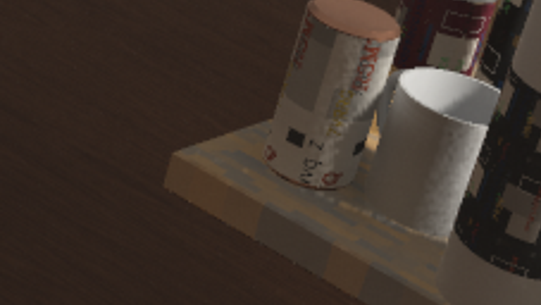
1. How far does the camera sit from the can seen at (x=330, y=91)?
roughly 1013 millimetres
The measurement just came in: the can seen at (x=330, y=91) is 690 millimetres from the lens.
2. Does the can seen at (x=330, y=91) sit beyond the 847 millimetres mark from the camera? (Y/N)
N
